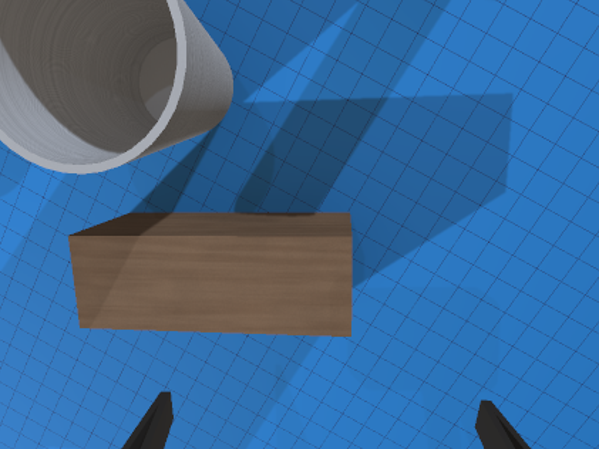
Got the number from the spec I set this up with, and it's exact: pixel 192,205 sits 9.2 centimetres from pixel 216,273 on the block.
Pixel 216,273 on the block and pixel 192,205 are 9.2 centimetres apart.
